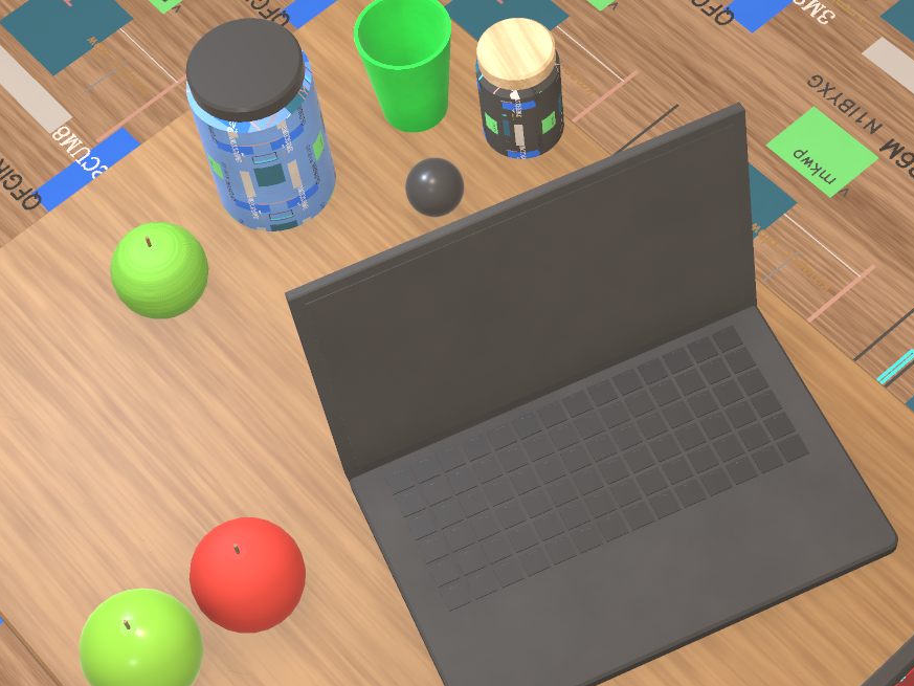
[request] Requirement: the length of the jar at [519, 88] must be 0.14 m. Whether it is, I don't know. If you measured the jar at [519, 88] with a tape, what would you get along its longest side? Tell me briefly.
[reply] Maybe 0.11 m.
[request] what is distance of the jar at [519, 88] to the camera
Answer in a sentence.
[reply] It's about 1.48 m away.
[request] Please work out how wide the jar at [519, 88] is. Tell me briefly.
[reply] Roughly 0.06 m.
